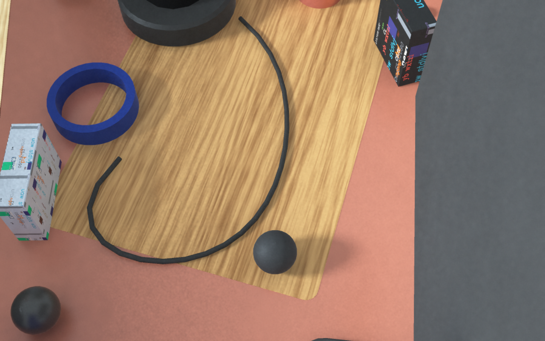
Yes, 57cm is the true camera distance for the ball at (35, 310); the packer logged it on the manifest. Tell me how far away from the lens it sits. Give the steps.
Depth = 57.0 cm (as stated)
No estimate is needed, so the answer is 57.0 cm.
